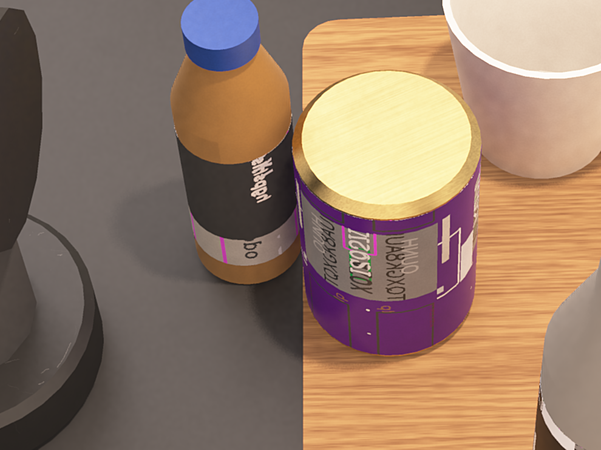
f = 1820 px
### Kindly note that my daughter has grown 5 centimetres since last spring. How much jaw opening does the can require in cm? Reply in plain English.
In reality, the can is 7.2 cm wide.

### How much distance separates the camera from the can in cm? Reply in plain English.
The camera is separated from the can by 69.4 cm.

